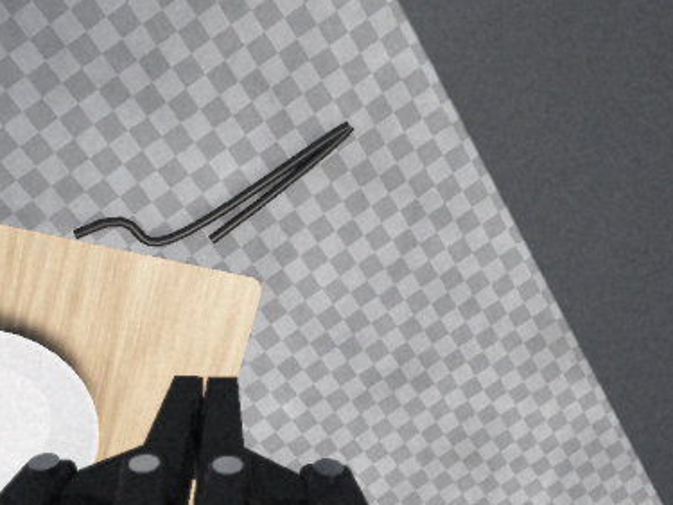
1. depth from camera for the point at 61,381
Approx. 380 mm.
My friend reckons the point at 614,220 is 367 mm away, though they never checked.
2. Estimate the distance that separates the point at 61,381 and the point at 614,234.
Approx. 1382 mm.
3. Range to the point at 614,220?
Approx. 1512 mm.
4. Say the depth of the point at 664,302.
Approx. 1611 mm.
